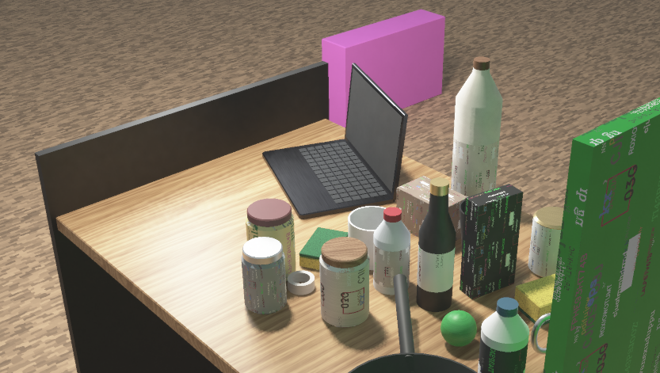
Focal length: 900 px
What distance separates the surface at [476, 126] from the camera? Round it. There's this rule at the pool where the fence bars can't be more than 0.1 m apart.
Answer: 1.7 m
